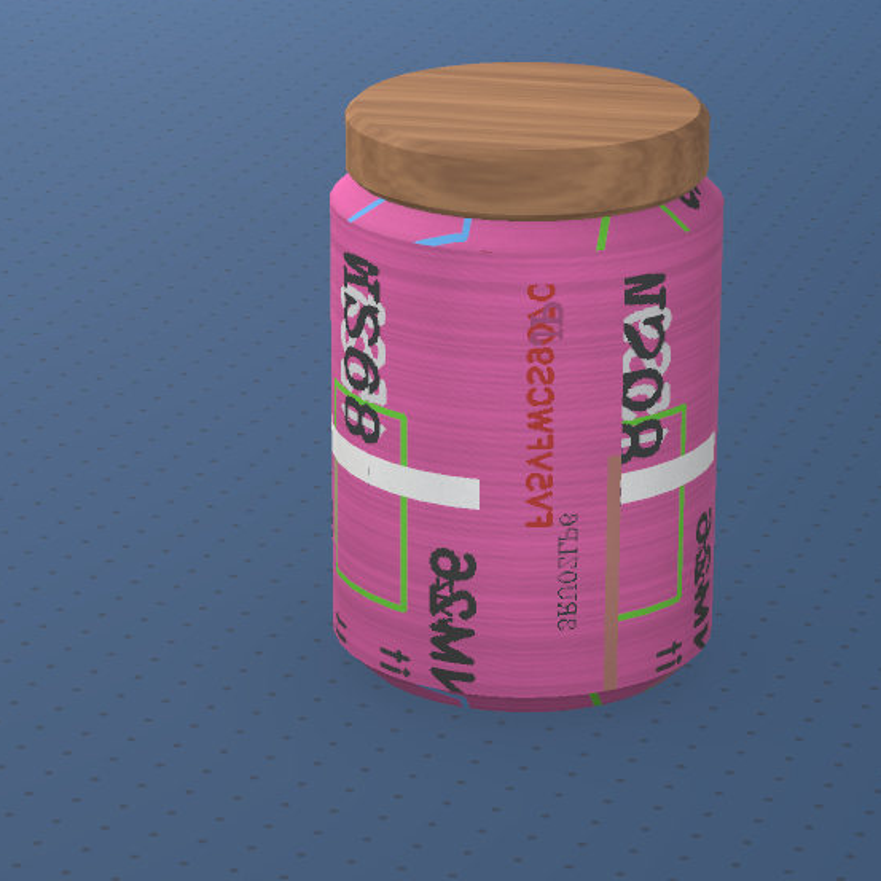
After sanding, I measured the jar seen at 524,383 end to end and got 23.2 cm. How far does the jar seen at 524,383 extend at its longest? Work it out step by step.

Physical span = 23.2 cm, as given
So the length is 23.2 cm.
